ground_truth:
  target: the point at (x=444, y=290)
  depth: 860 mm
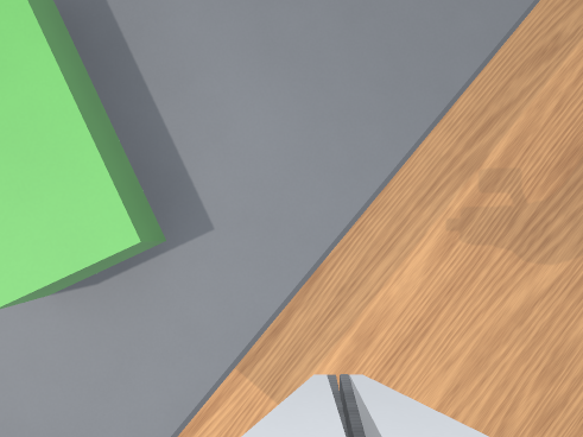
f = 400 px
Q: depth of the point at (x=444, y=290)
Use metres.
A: 0.86
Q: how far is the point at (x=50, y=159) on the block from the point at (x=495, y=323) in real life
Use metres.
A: 0.945
